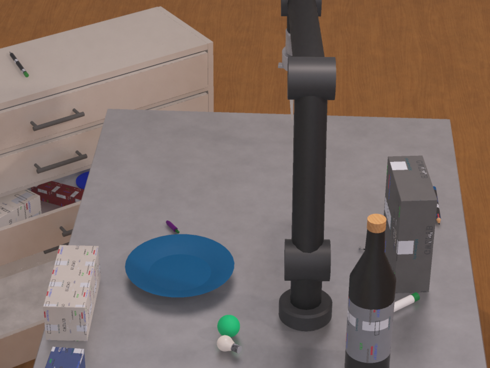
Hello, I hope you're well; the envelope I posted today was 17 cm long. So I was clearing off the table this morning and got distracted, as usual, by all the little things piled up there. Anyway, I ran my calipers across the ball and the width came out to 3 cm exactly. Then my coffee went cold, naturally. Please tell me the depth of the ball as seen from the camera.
about 182 cm

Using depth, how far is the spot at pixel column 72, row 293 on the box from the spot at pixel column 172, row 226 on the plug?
about 27 cm

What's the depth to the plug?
about 205 cm

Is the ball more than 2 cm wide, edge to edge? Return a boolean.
true

